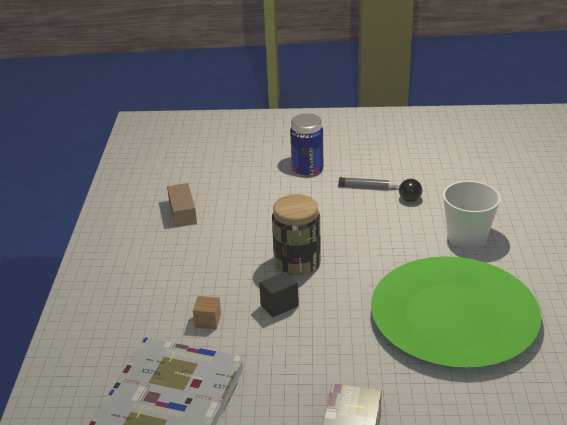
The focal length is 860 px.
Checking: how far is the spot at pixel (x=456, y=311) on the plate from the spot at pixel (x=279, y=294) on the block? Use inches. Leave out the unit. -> 10.5
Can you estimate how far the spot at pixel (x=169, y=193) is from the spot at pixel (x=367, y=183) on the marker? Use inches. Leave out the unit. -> 14.1
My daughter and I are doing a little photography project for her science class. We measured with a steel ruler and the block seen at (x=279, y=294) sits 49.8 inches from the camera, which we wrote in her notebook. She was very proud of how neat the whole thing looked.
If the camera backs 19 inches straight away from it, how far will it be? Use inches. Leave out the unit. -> 68.8
